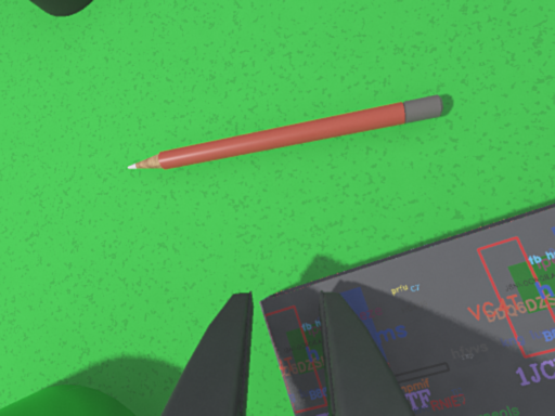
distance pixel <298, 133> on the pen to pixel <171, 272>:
3.2 inches.
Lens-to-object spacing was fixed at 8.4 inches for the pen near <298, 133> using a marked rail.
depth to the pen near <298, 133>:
8.4 inches.
